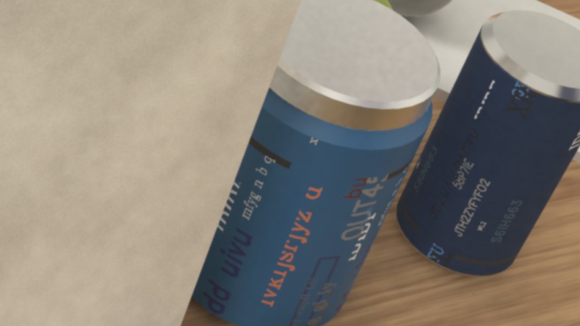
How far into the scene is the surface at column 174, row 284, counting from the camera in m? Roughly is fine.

0.49m.

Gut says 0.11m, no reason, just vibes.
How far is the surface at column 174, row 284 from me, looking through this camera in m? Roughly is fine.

0.49m.

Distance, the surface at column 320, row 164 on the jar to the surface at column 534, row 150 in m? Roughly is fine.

0.13m.

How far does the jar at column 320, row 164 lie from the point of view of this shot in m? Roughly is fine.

0.52m.

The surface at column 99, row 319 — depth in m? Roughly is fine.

0.47m.

